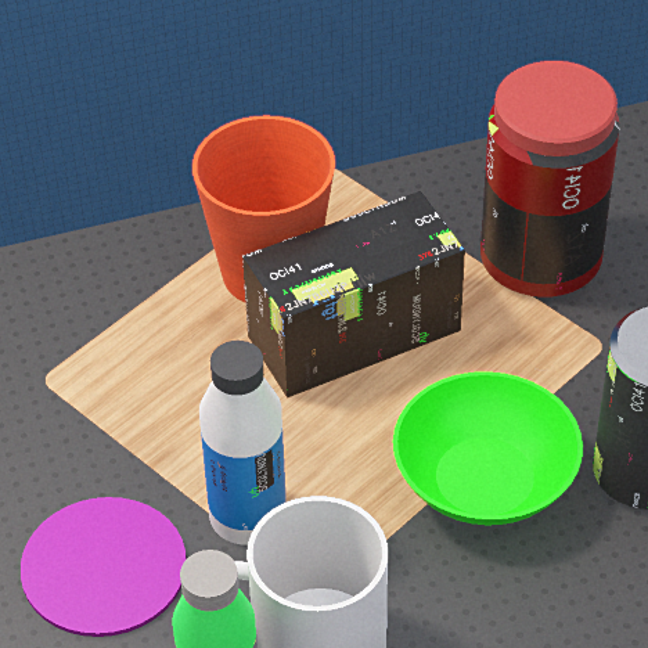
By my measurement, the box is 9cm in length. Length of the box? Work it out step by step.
Real size = 9.0 cm (given)
There's nothing to calculate: the length is 9.0 cm.
